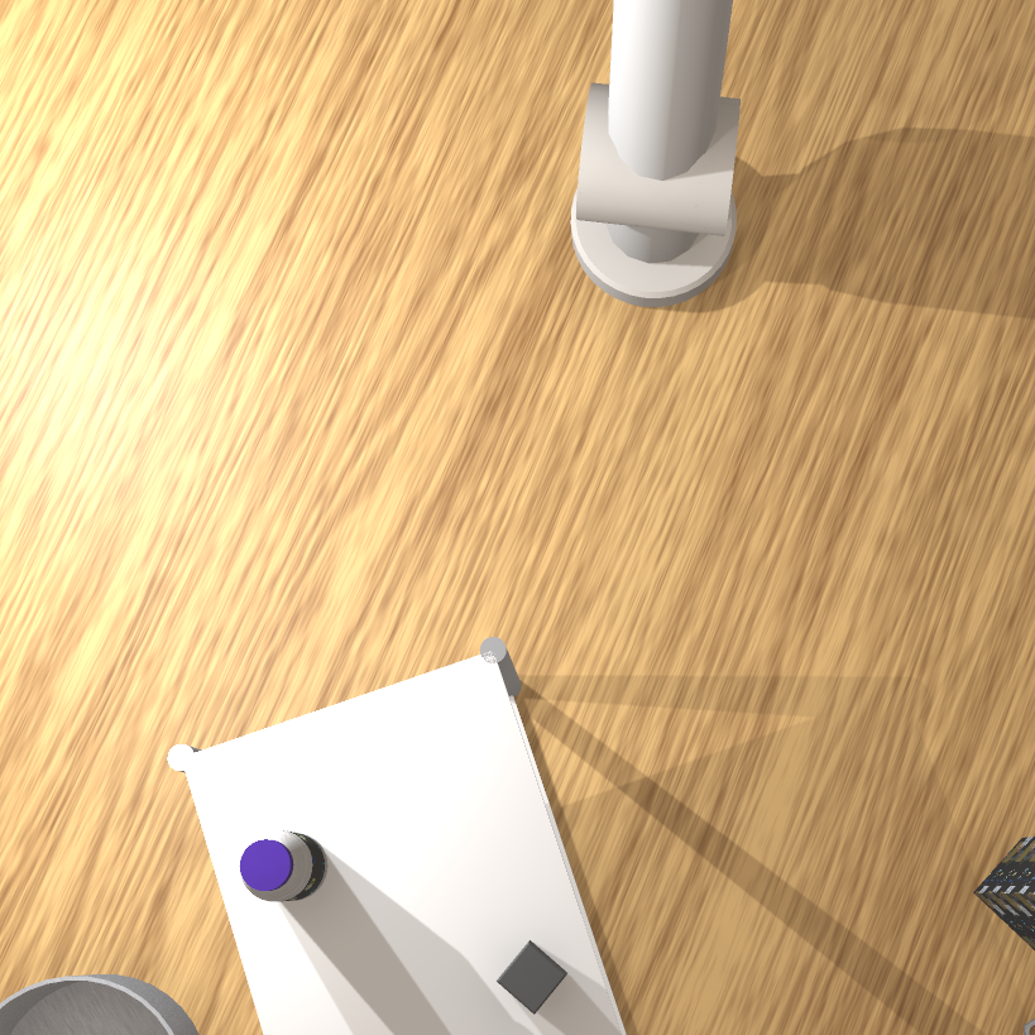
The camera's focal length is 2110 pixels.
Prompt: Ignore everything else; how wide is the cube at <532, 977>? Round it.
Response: 3cm

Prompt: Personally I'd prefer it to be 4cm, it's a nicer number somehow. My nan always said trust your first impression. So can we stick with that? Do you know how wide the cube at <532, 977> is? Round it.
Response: 3cm

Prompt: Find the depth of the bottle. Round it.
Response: 125cm

